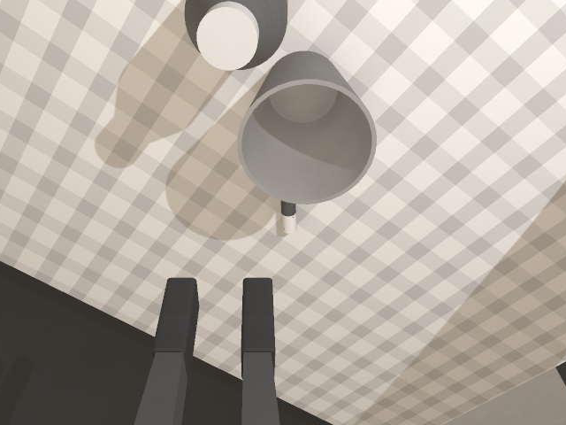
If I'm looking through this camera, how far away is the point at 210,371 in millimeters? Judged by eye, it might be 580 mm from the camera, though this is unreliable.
The depth at the point at 210,371 is 738 mm.
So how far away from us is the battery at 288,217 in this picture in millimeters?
The battery at 288,217 sits 445 mm from the camera.
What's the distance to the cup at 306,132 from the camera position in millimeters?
Measured from the camera, the cup at 306,132 is 388 mm away.
